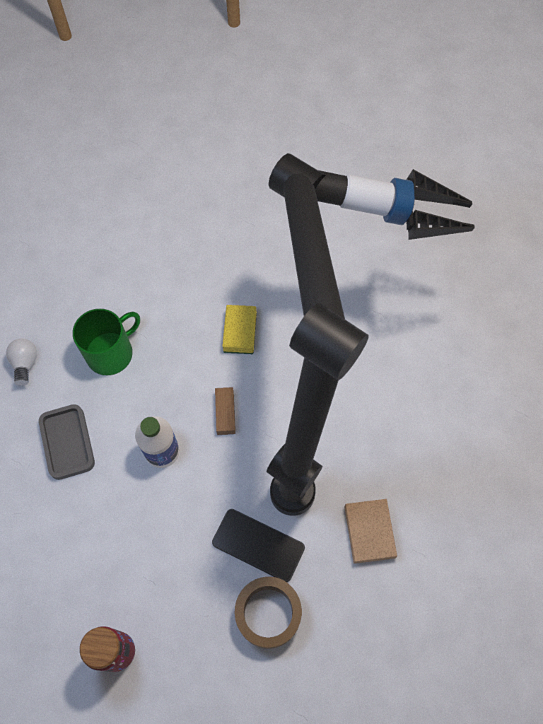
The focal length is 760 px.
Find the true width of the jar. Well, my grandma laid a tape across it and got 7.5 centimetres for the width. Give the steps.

Real span ≈ 7.5 cm (from the question)
Answer: 7.5 cm
